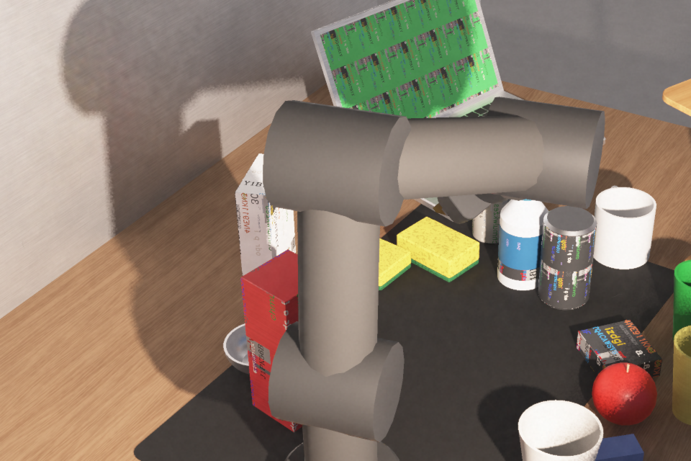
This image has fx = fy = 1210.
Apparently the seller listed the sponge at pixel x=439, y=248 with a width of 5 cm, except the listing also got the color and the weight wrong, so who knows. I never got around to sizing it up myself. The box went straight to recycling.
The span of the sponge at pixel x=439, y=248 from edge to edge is 7 cm.
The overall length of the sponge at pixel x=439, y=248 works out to 11 cm.
